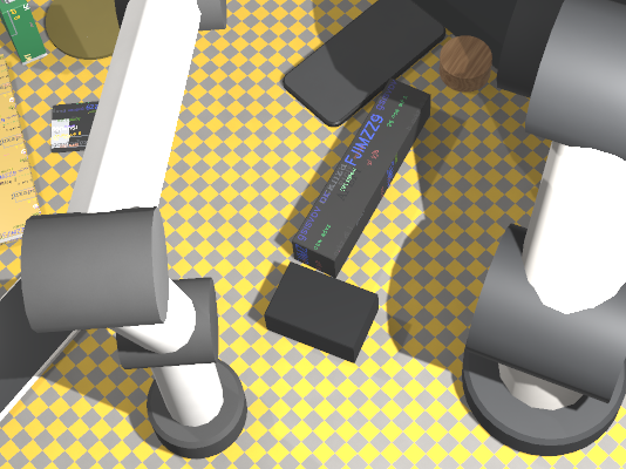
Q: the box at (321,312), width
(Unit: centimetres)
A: My estimate is 6.2 centimeters.
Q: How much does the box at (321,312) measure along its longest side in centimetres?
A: Approximately 8.7 centimeters.
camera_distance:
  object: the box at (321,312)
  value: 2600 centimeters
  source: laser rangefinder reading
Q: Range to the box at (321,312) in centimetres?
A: It looks closer to 115.5 centimeters, so I'd double-check that 2600 centimeters.
